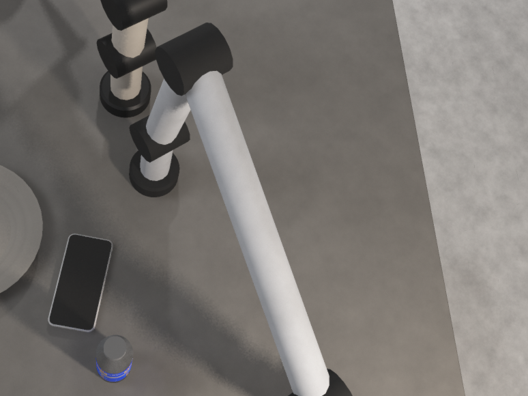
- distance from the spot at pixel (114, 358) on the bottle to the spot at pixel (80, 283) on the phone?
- Just about 20.4 cm.
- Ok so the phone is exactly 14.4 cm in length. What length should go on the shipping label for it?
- 14.4 cm.
